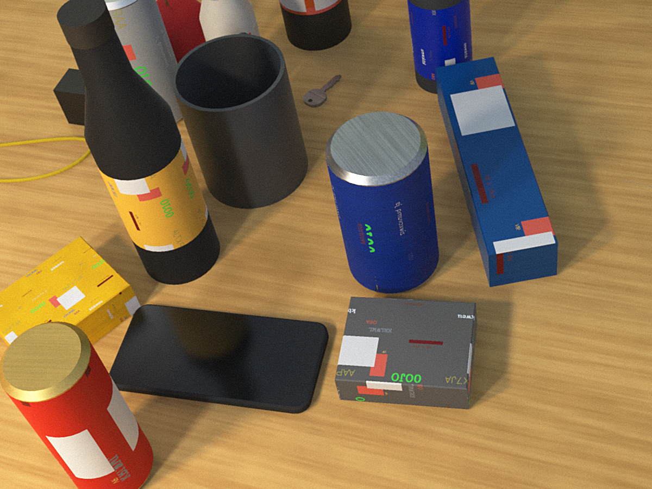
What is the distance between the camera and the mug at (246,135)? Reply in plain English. About 73.6 cm.
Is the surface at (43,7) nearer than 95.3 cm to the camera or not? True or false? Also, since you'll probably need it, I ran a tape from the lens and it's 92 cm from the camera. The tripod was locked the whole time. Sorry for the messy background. true
